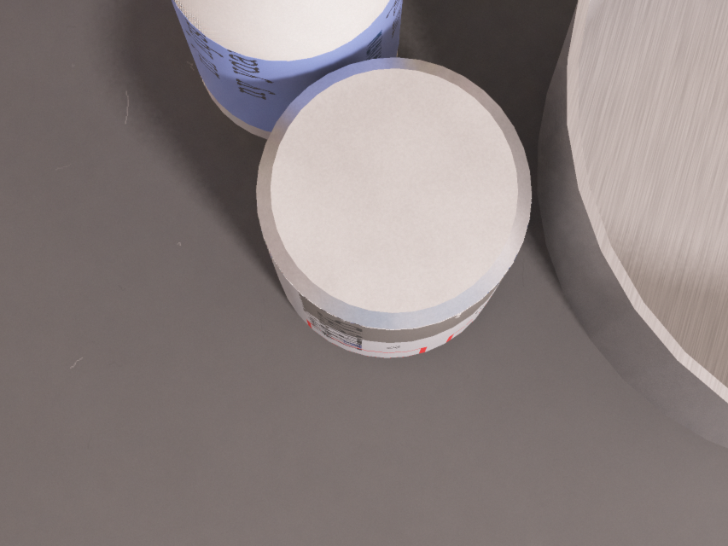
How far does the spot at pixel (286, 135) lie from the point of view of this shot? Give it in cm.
Around 49.4cm.
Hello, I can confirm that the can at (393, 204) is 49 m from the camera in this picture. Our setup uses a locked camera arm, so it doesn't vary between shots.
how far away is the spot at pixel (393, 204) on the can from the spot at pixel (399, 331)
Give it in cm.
Around 3.5cm.
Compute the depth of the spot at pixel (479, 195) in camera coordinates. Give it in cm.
Around 49.2cm.
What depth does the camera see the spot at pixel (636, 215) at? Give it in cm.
Around 59.9cm.
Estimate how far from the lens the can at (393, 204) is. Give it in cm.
Roughly 49.2cm. The 49 m figure must have the wrong number or unit.
